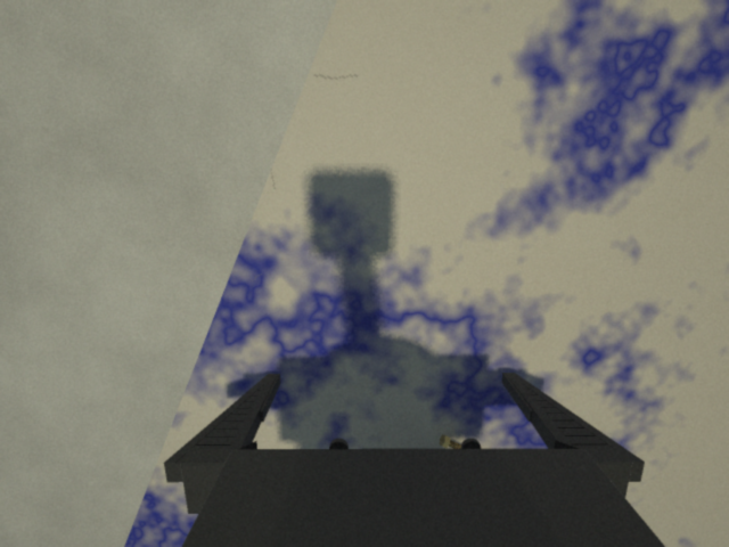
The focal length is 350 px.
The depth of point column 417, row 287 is 143 millimeters.
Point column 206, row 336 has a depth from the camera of 147 millimeters.
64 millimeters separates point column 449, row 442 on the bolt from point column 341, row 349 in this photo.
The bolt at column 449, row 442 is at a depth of 156 millimeters.
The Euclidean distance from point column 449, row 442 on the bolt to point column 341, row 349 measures 64 millimeters.
